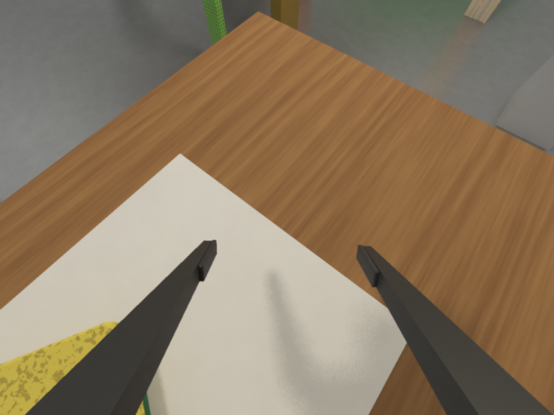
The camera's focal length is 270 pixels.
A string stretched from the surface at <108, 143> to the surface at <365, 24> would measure 79.5 in.
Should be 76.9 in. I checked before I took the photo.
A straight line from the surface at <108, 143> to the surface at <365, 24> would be 76.9 in long.
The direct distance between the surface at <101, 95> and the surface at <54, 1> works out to 38.8 in.
